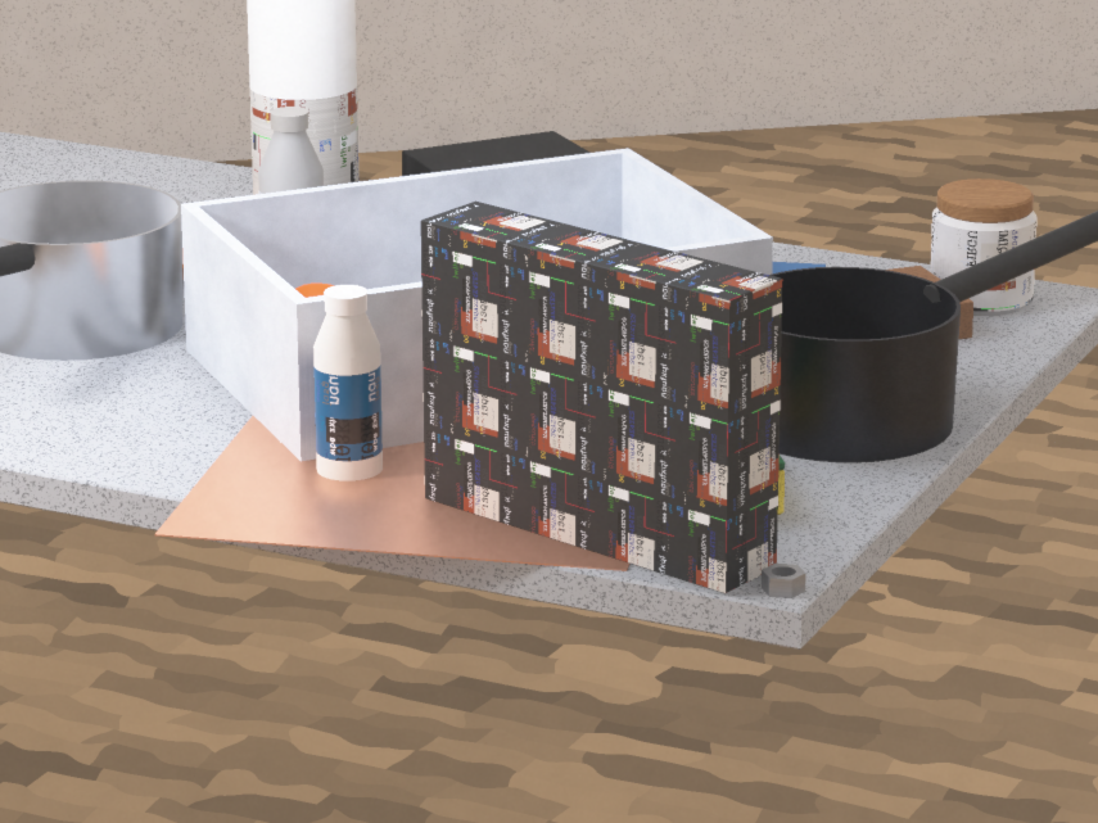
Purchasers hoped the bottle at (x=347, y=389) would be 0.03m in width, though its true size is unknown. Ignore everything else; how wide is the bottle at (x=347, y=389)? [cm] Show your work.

Distance from the camera ~ 249.7 cm
Opposite edges: (315, 383), (381, 382)
Apparent size = sqrt((381 - 315)**2 + (383 - 382)**2) = 66 px
Focal length ~ 3530 px
True size = distance from the camera * apparent size / focal length = 249.7 * 66 / 3530 = 4.7 cm
